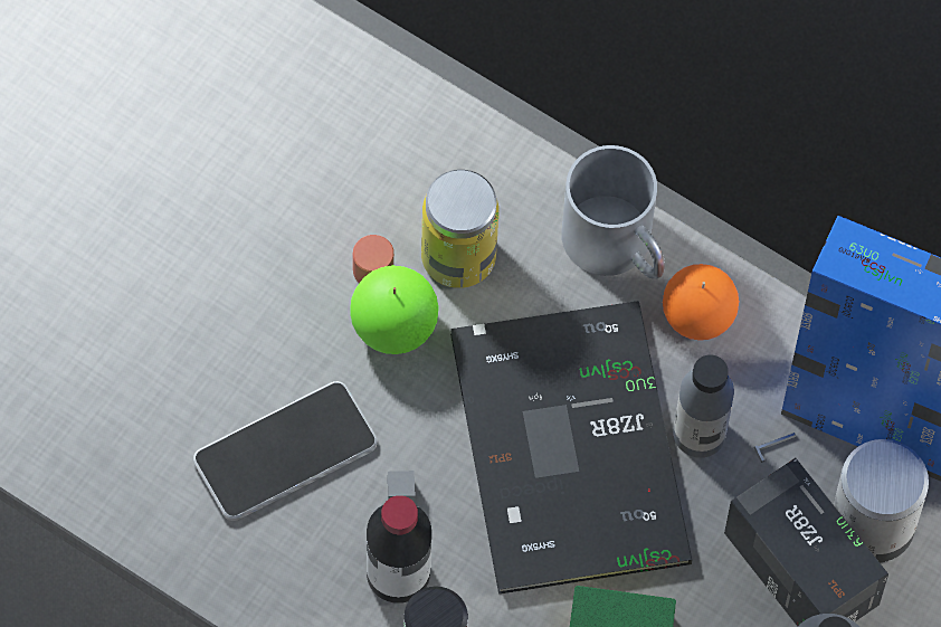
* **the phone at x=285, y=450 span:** 15 cm
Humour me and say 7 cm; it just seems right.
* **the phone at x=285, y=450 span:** 15 cm
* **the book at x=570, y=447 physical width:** 17 cm
